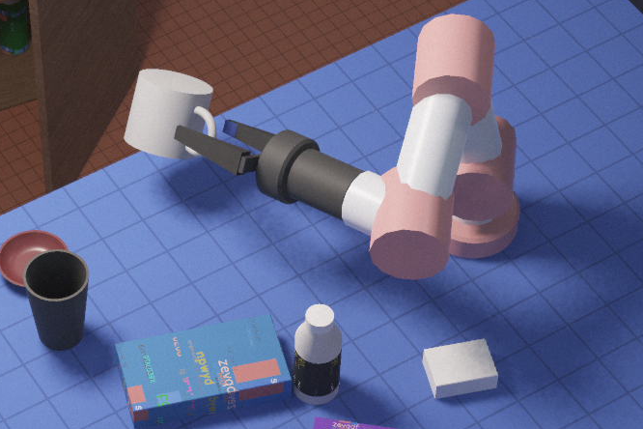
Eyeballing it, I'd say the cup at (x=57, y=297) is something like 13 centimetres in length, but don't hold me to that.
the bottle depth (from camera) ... 251 centimetres
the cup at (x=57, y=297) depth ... 263 centimetres
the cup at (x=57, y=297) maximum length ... 11 centimetres
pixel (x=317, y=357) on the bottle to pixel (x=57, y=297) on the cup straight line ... 31 centimetres
